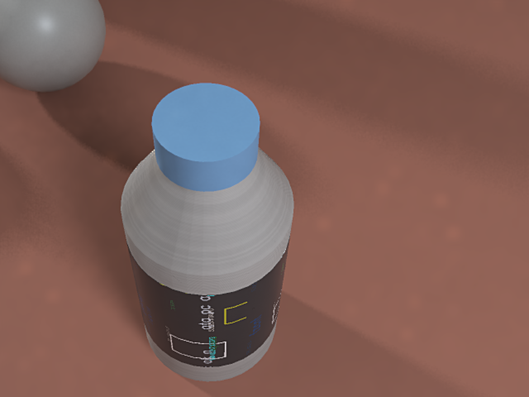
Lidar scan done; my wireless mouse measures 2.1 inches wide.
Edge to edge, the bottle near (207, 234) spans 2.1 inches.
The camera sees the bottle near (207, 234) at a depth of 7.4 inches.
